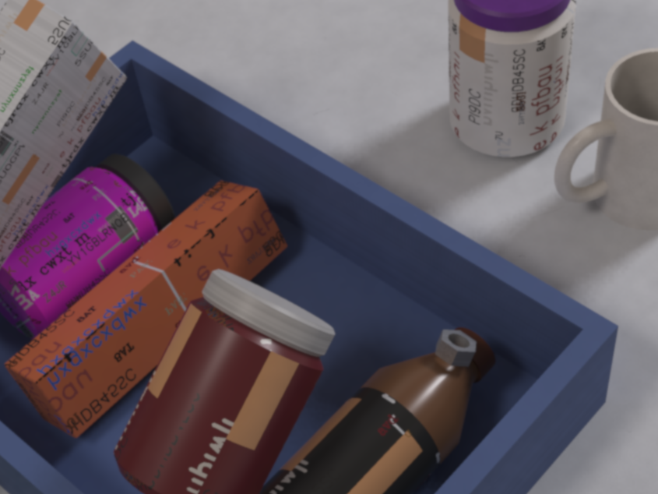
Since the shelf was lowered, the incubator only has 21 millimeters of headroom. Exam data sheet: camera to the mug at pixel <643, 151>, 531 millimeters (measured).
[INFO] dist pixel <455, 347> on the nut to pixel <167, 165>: 208 millimeters.
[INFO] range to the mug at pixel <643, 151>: 531 millimeters.
